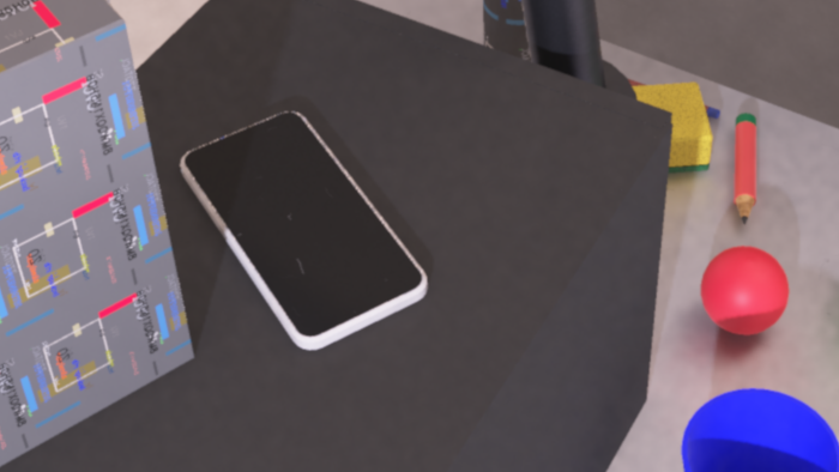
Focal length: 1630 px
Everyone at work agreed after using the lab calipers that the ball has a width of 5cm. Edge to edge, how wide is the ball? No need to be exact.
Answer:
5cm
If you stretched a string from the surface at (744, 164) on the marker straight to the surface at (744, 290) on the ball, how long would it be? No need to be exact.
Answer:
Straight line: 13cm.
